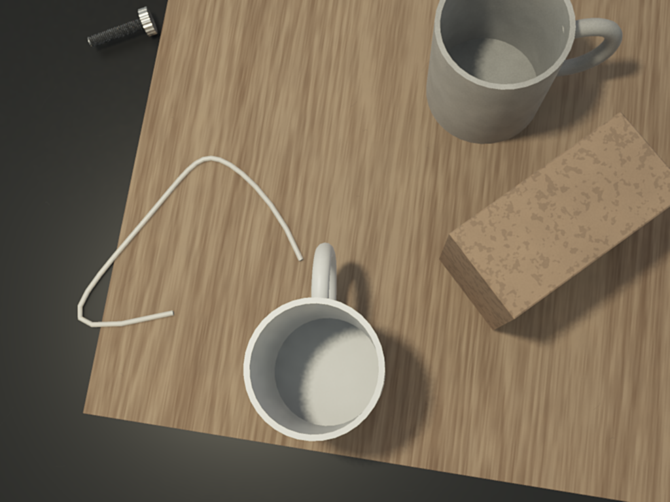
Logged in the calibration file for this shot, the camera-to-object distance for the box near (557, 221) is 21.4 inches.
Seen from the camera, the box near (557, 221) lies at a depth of 21.4 inches.
